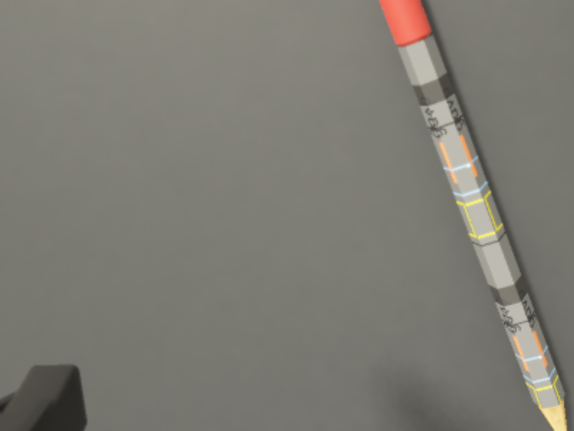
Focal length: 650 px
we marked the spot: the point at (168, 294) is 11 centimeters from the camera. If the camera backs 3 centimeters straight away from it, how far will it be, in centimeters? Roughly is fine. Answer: 14
